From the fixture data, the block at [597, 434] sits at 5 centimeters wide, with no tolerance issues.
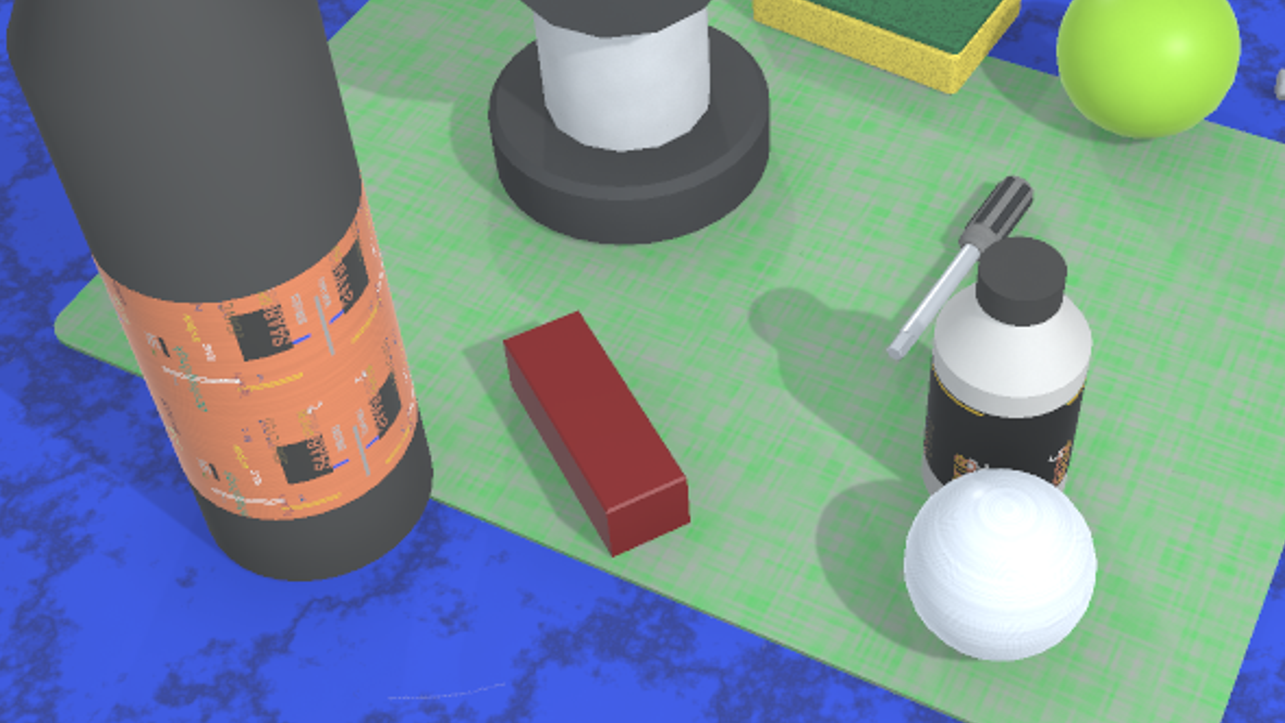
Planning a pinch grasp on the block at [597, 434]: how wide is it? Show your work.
Real size = 5.0 cm, as given
No estimate is needed, so the answer is 5.0 cm.
